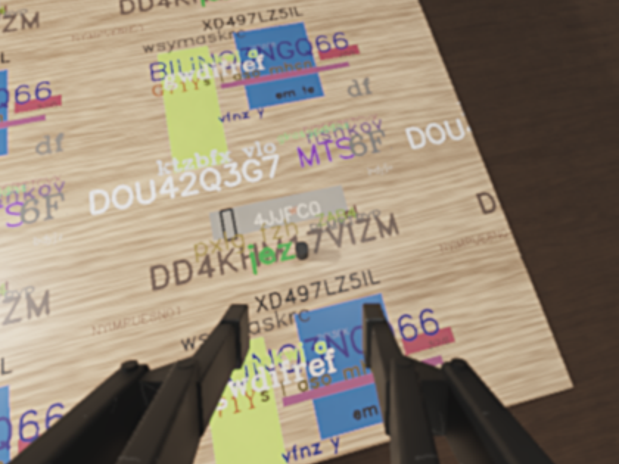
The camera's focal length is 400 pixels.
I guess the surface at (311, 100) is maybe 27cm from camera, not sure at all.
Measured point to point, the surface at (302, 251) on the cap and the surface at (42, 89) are 40.9cm apart.
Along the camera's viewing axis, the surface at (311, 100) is 52.9cm out.
